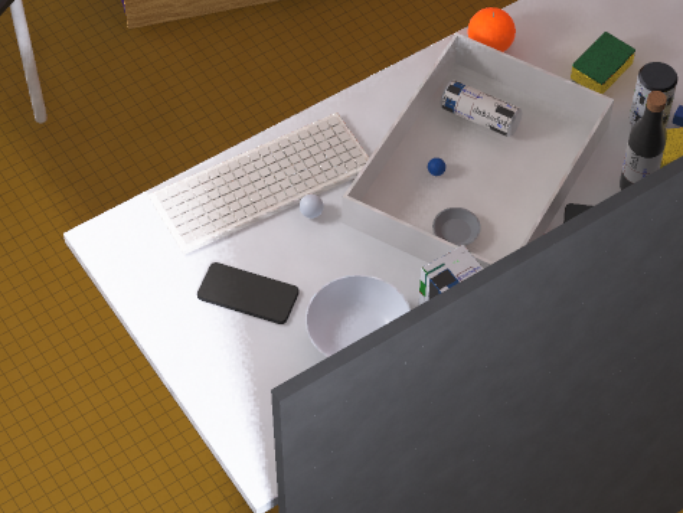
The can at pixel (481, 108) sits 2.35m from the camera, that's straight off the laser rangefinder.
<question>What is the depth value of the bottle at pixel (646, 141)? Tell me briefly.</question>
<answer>The bottle at pixel (646, 141) has a depth from the camera of 2.22m.</answer>
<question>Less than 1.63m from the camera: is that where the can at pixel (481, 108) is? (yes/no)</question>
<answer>no</answer>
